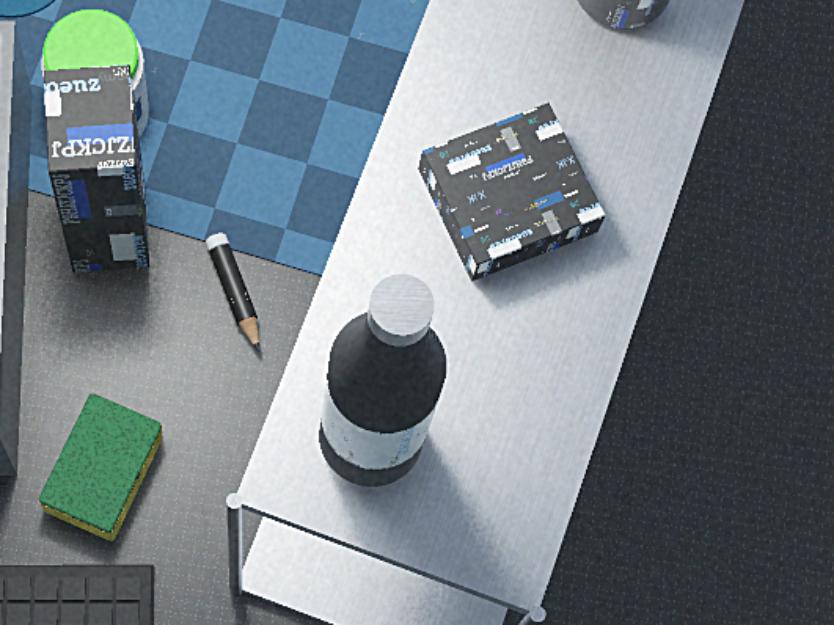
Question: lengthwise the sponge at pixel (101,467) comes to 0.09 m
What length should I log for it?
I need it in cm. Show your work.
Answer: True size ≈ 9.0 cm, as given
Answer: 9.0 cm
